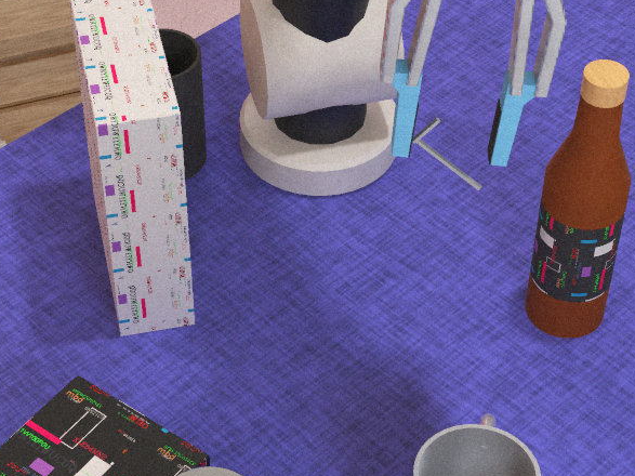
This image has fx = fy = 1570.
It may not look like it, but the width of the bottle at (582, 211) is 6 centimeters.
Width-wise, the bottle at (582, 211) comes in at 6 centimeters.
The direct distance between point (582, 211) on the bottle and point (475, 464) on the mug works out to 21 centimeters.
